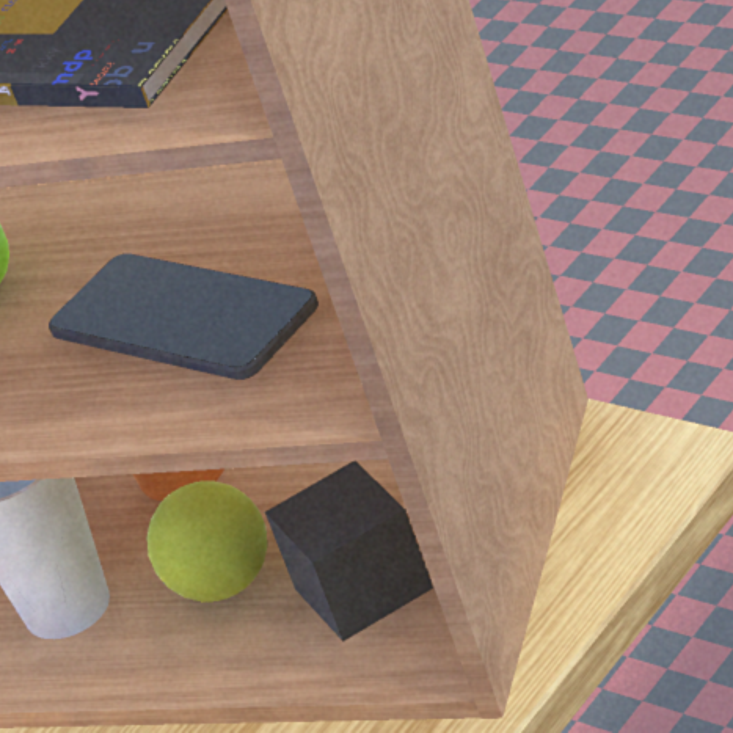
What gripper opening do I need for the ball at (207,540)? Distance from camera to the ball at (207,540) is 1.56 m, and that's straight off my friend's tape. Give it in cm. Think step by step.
Distance from the camera = 156.0 cm (from the question)
Opposite edges: (164, 583), (249, 499)
Size in the image = √((249 - 164)² + (583 - 499)²) = 120 px
Focal length ≈ 2850 px
Physical size = distance from the camera · size in the image / focal length = 156.0 · 120 / 2850 = 6.6 cm
